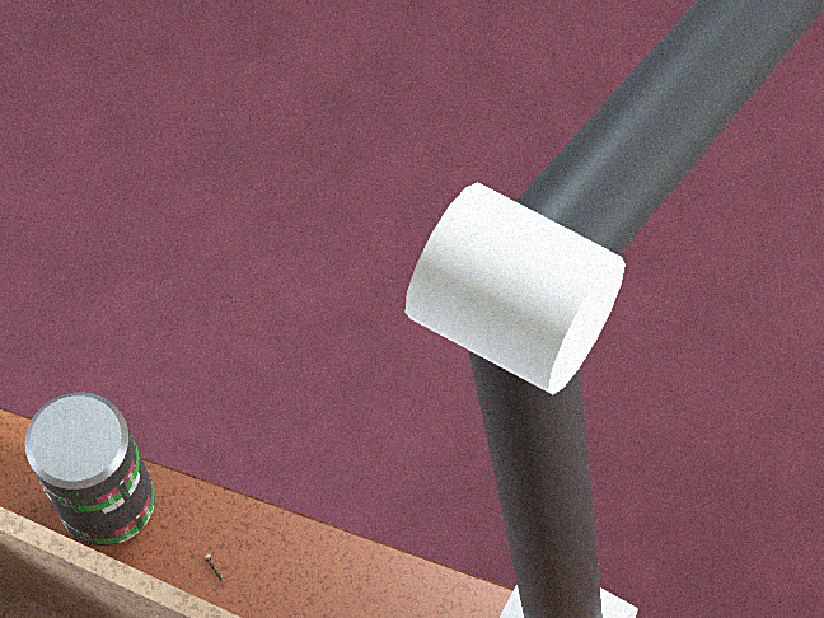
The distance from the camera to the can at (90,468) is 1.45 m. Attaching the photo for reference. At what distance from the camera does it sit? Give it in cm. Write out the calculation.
Depth ≈ 145.0 cm (from the question)
No estimate is needed, so the answer is 145.0 cm.
